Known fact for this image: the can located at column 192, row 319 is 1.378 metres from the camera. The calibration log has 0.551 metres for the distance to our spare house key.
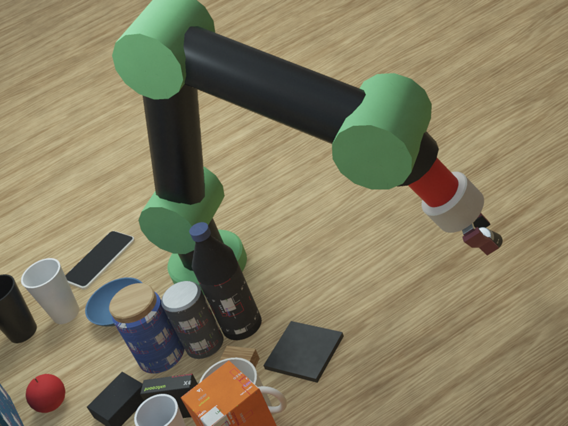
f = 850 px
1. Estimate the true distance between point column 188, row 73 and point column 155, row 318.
It comes to 0.405 metres.
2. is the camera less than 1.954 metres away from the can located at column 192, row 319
yes
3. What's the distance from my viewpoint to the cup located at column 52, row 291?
The depth is 1.551 metres.
